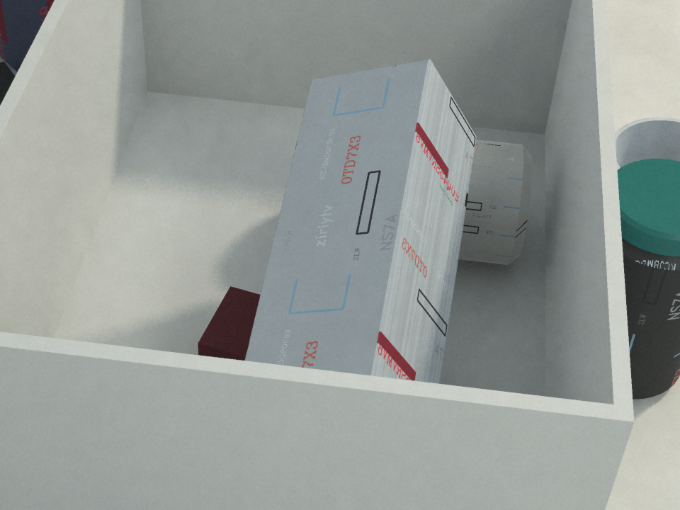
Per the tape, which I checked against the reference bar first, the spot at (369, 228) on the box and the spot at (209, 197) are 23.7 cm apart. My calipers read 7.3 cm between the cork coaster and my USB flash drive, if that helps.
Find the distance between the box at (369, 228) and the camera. 61 cm.
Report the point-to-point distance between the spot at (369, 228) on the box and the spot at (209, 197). 23.7 cm.
